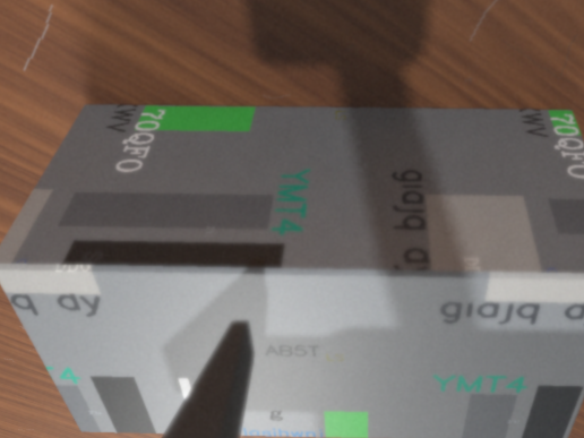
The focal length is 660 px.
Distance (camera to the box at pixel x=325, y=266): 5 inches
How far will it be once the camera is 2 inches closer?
3 inches

